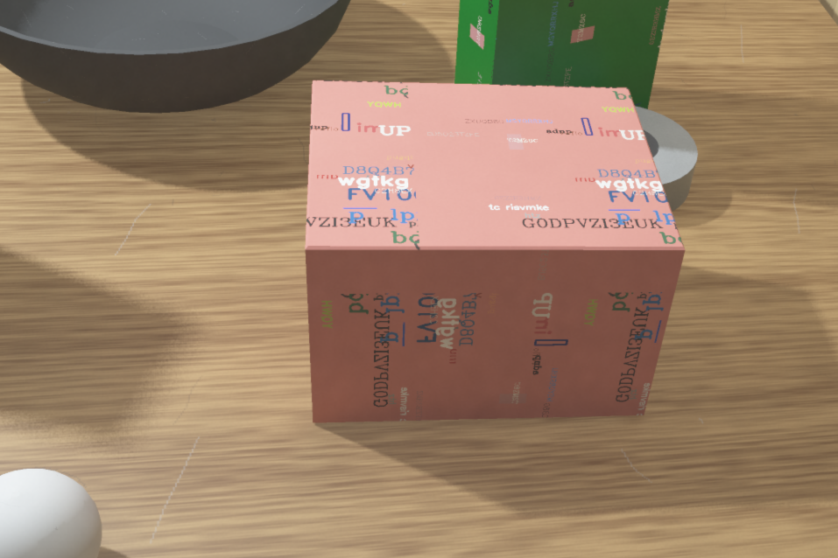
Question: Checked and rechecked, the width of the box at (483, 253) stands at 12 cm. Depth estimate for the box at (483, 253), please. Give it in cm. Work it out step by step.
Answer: Actual size ~ 12.0 cm (as stated)
Edge pixels: (306, 251), (684, 251)
Apparent size = 684 - 306 = 378 px
Focal length ~ 1110 px
Depth = focal length * actual size / apparent size = 1110 * 12.0 / 378 = 35.2 cm
